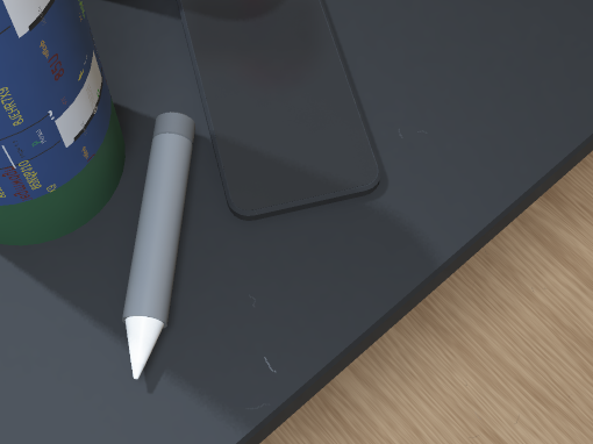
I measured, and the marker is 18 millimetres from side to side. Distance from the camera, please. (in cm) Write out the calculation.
Physical span = 1.8 cm (your figure)
Opposite edges: (135, 241), (177, 248)
Apparent span = √((177 - 135)² + (248 - 241)²) = 43 px
Focal length ≈ 840 px
Distance from the camera = focal length × physical span / apparent span = 840 × 1.8 / 43 = 35.2 cm
